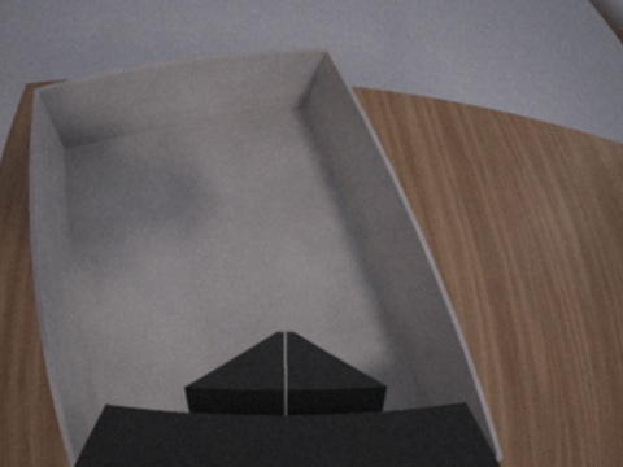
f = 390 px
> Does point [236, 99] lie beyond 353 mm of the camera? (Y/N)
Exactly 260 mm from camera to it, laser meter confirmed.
N
